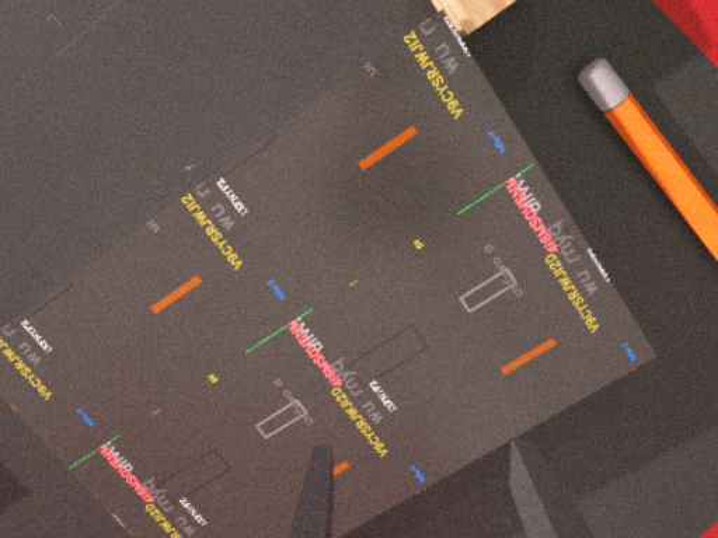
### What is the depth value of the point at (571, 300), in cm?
18.9

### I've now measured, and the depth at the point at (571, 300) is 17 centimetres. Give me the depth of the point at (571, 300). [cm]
17

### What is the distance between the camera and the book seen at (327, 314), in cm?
17.3

